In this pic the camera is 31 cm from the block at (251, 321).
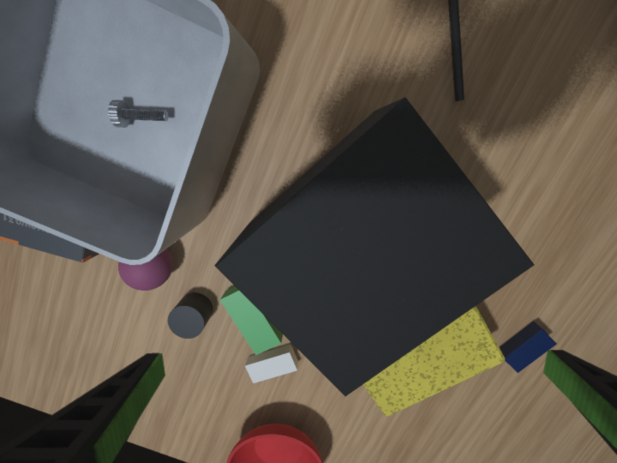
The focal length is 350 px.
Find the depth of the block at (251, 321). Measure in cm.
31

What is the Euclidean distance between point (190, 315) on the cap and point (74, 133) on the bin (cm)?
17.8

